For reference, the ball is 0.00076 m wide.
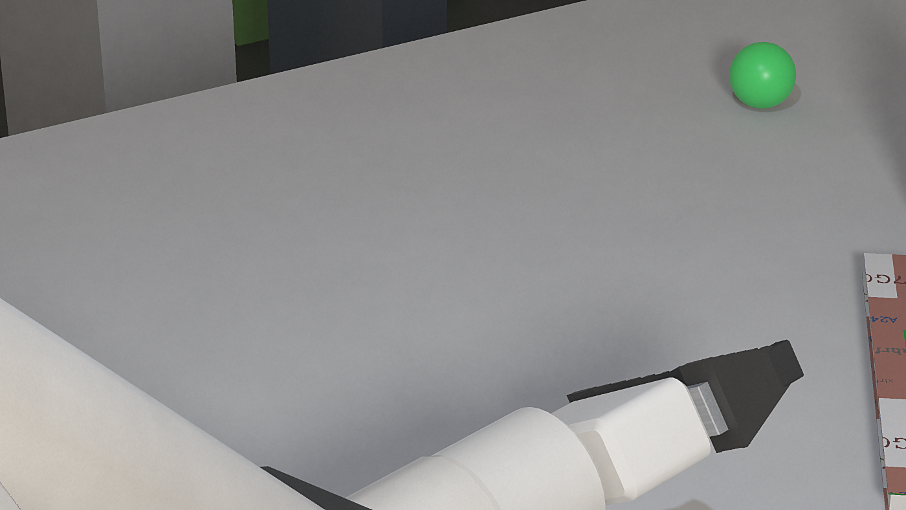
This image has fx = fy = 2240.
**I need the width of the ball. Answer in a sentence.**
I think there's been a mix-up: it looks like 0.04 m, not 0.00076 m.

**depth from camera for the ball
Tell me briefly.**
1.42 m, roughly.

